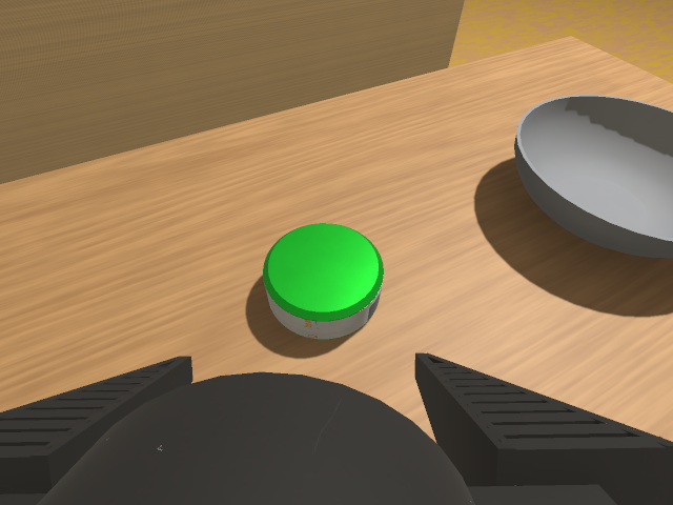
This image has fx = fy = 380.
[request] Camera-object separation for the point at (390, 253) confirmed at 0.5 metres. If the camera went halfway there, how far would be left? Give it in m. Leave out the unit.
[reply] 0.25
